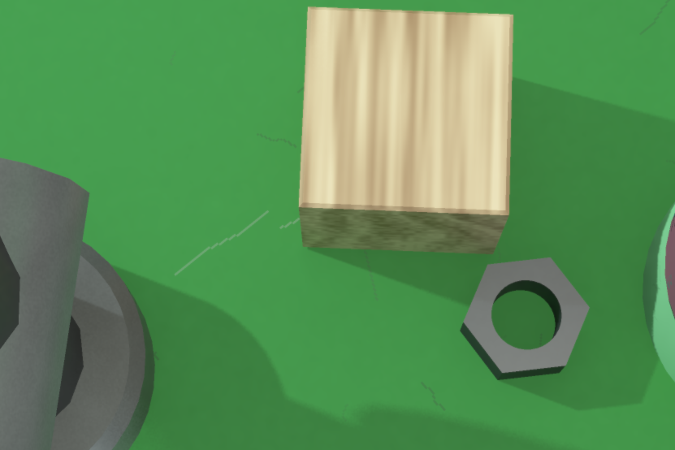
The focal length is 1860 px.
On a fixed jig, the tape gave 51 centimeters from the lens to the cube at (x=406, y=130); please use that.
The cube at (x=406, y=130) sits 51 centimeters from the camera.
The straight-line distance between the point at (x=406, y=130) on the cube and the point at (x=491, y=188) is 2.8 centimeters.
